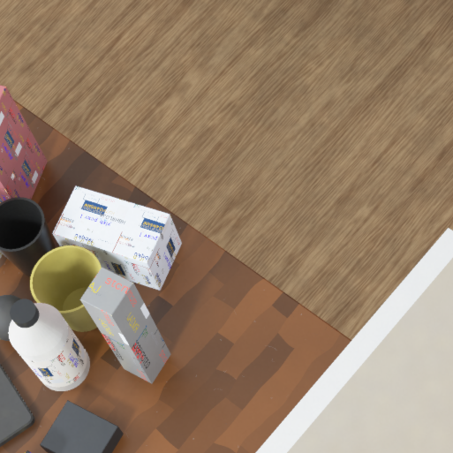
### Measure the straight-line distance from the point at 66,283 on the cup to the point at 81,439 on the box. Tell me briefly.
Looks like 0.21 m.

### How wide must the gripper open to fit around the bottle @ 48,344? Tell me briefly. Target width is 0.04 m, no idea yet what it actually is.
The bottle @ 48,344: about 0.06 m.

